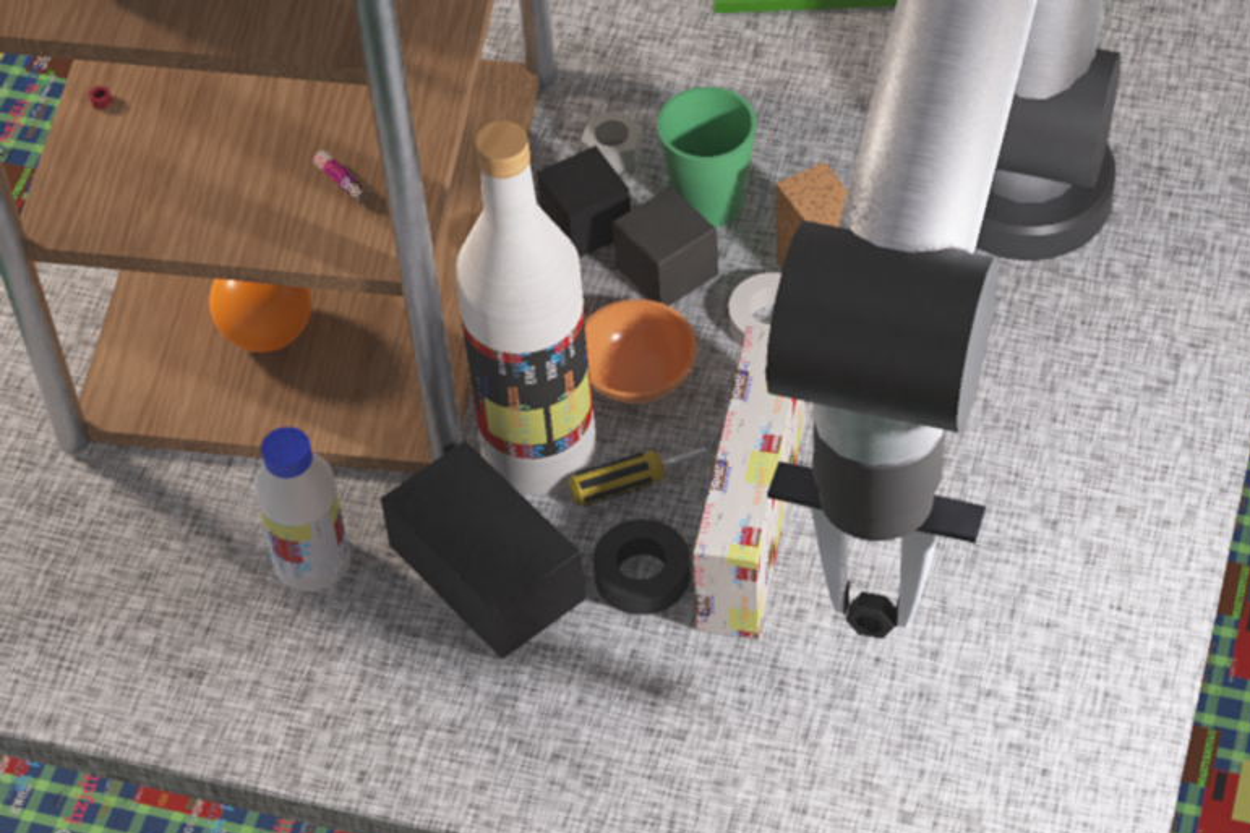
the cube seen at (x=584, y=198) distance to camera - 2.09 meters
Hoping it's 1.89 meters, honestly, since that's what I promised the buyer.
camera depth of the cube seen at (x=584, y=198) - 2.09 meters
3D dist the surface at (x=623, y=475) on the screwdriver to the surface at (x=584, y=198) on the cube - 0.22 meters
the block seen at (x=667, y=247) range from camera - 2.06 meters
